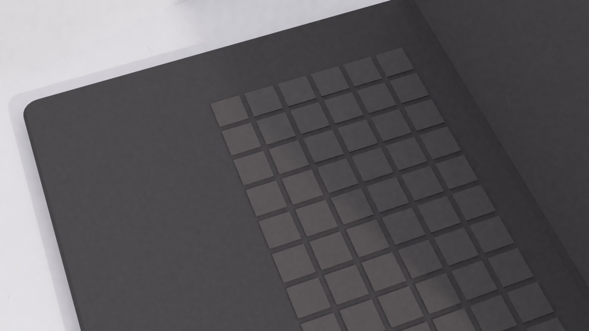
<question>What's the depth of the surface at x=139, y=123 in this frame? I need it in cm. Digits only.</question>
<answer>47</answer>
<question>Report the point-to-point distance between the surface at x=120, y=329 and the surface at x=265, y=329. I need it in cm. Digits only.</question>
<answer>6.6</answer>
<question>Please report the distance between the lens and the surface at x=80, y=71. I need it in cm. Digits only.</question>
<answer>50.3</answer>
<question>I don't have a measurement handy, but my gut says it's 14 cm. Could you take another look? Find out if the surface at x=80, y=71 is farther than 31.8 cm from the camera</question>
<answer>Yep.</answer>
